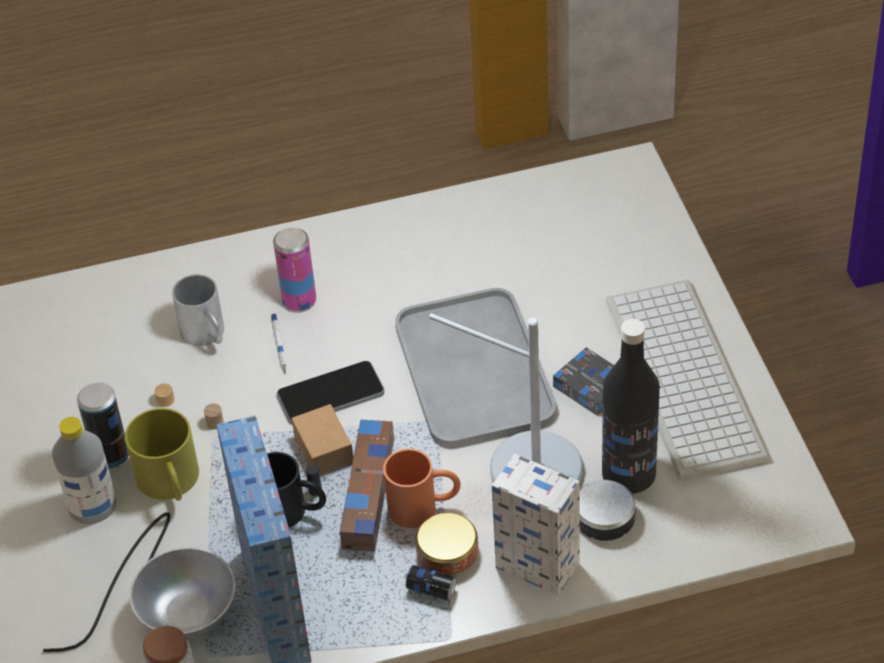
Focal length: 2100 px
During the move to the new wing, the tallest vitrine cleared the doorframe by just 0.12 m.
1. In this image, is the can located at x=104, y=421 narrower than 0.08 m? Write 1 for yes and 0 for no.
1
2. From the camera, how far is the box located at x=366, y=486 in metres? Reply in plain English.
Relative to the camera, the box located at x=366, y=486 sits at a depth of 2.9 m.
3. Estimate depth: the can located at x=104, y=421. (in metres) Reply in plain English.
The distance from the camera to the can located at x=104, y=421 is 2.91 m.
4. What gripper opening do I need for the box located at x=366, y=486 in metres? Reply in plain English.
In reality, the box located at x=366, y=486 is 0.05 m wide.
